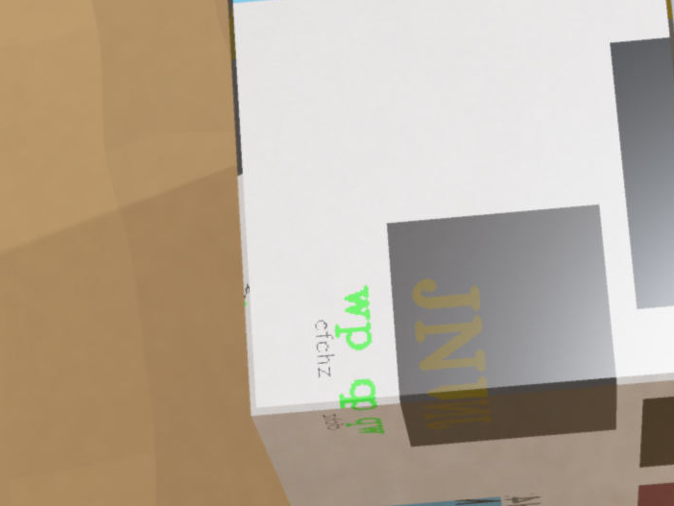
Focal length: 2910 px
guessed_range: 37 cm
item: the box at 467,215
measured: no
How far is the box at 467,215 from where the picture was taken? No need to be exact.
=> 38 cm.
